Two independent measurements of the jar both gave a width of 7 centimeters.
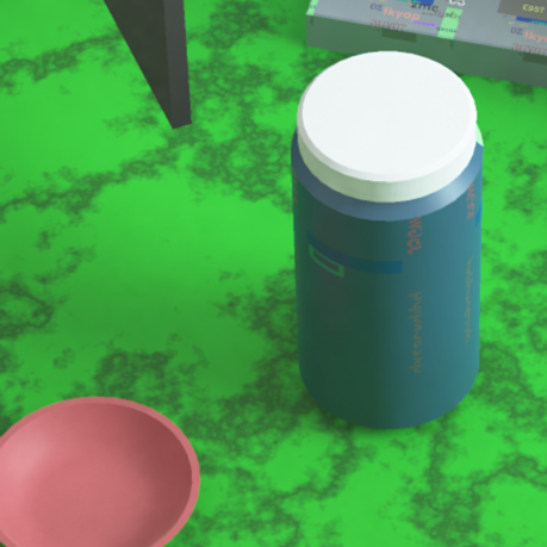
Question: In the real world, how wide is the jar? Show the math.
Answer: Real size = 7.0 cm, as given
There's nothing to calculate: the width is 7.0 cm.
